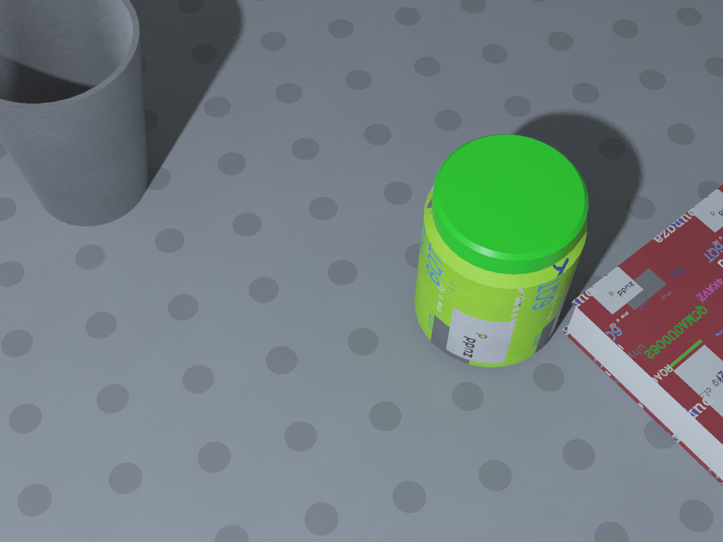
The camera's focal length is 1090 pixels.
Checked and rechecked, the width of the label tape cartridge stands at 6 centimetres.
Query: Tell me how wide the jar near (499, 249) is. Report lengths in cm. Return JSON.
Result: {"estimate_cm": 7}
